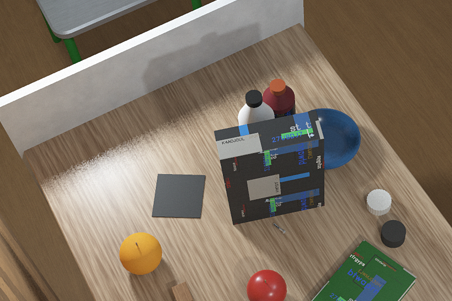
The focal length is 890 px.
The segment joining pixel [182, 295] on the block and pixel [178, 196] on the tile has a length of 0.21m.
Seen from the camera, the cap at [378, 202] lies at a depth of 1.65m.
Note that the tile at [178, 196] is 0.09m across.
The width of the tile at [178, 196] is 0.09m.
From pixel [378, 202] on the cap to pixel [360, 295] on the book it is 0.19m.
